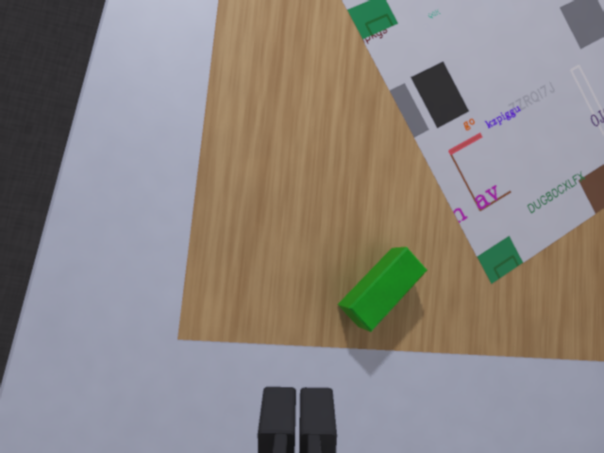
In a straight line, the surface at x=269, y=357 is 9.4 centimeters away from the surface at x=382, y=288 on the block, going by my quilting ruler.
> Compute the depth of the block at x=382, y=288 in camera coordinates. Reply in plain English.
It's 29 centimeters away.
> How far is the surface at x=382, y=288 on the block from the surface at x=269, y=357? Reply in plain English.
Straight line: 9.4 centimeters.
